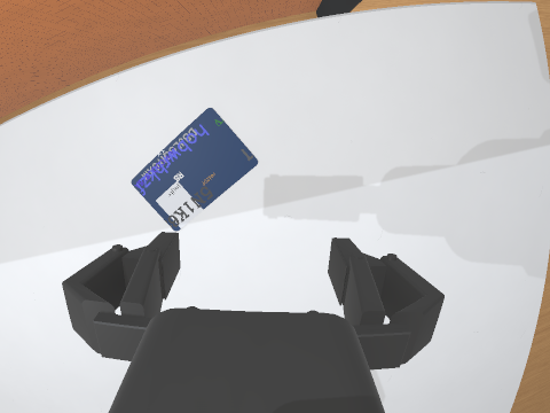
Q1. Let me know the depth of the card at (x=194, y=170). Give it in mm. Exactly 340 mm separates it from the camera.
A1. 340 mm.

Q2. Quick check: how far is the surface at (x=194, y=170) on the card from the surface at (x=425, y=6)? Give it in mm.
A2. 289 mm.

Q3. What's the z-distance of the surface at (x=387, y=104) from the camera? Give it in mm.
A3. 324 mm.

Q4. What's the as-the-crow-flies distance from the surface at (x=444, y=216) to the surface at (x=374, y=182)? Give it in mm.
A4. 94 mm.

